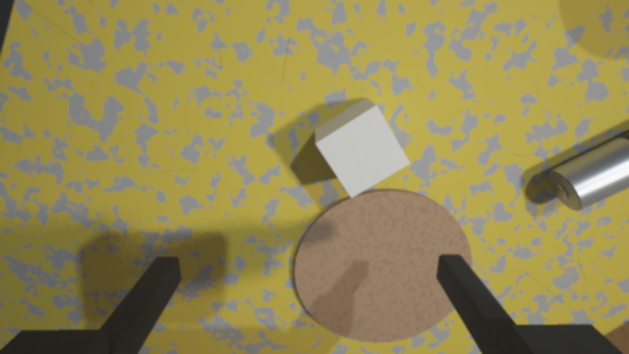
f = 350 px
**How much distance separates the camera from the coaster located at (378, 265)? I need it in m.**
0.178

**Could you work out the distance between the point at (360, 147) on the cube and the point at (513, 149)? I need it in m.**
0.081

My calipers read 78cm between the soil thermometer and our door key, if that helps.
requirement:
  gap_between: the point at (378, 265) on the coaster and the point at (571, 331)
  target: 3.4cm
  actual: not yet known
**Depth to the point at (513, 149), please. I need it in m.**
0.162

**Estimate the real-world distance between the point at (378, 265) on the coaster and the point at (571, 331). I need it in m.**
0.106

